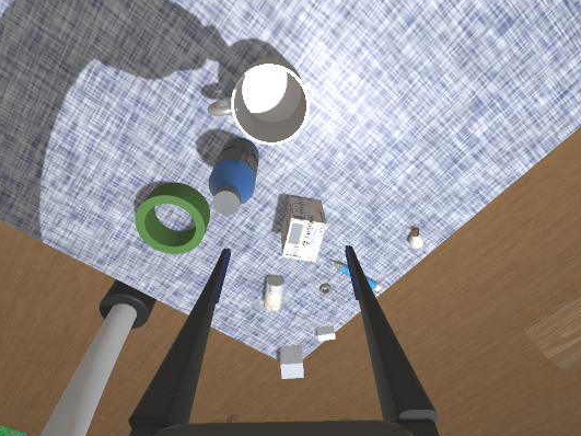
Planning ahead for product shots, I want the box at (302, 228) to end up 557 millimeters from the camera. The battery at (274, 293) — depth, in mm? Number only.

610

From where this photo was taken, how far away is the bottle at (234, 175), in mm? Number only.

396

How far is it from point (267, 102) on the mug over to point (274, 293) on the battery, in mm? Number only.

326

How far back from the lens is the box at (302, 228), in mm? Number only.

492

